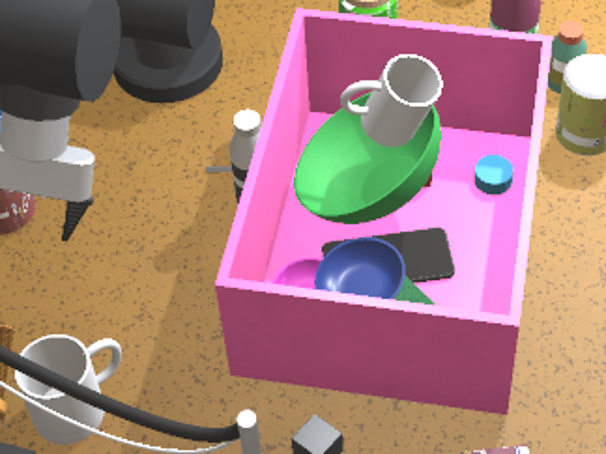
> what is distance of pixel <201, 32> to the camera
1.68 m
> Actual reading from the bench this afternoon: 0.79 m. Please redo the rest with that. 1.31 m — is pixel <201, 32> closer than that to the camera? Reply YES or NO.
YES
